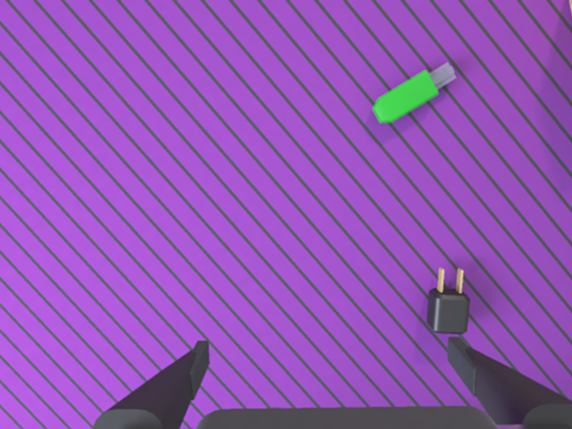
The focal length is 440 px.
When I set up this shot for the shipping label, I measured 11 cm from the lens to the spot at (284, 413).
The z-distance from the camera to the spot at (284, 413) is 11 cm.
